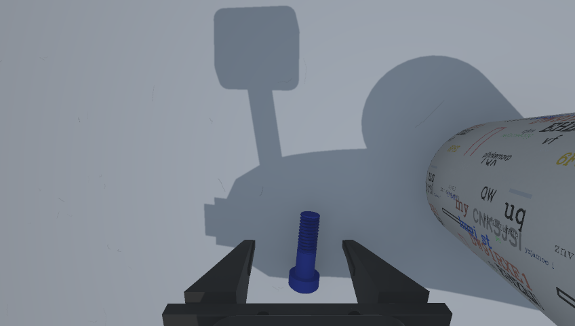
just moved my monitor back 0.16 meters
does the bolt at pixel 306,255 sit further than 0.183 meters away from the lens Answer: No.
